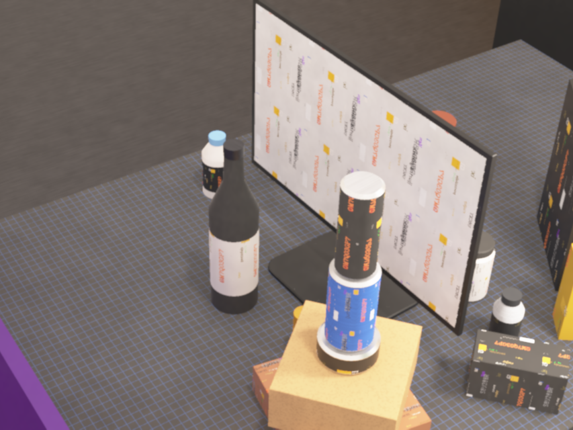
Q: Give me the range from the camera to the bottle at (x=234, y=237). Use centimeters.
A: About 150.5 centimetres.
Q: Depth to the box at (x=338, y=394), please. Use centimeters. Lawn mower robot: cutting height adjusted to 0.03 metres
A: About 131.5 centimetres.
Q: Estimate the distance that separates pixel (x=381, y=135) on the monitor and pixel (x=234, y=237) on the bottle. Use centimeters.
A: About 26.9 centimetres.
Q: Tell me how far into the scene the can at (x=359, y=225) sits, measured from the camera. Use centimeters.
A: About 119.4 centimetres.
